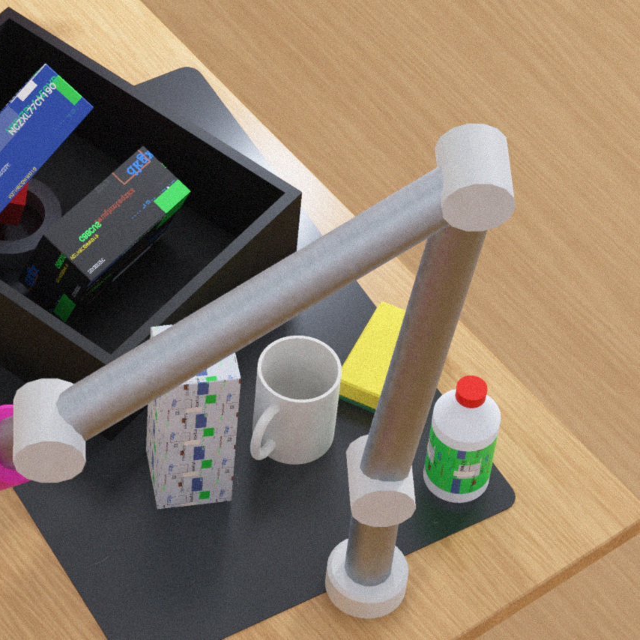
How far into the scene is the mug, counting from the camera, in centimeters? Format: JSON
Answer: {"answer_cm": 286}
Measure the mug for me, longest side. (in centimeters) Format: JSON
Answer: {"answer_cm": 13}
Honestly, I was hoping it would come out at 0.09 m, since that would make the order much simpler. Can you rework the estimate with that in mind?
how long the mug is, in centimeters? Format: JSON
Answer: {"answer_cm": 13}
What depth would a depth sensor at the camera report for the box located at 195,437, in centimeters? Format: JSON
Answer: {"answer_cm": 281}
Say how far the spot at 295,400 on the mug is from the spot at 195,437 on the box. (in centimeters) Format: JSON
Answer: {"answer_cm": 11}
